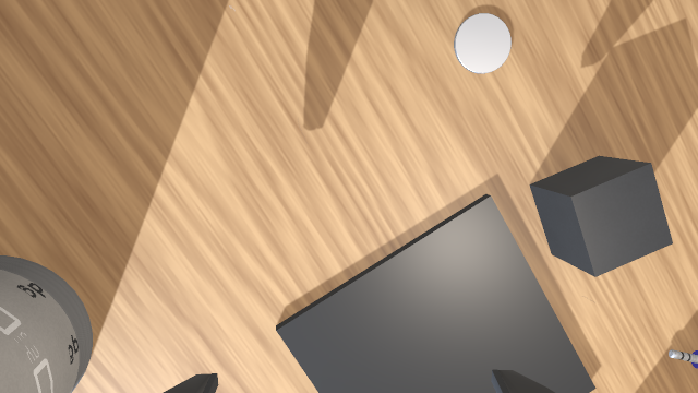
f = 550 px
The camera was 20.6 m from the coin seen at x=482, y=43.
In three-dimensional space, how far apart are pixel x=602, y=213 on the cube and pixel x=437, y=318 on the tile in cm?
7.3 cm
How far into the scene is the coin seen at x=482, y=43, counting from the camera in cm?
About 20.6 cm, going by the photo. Is 20.6 m a typo?
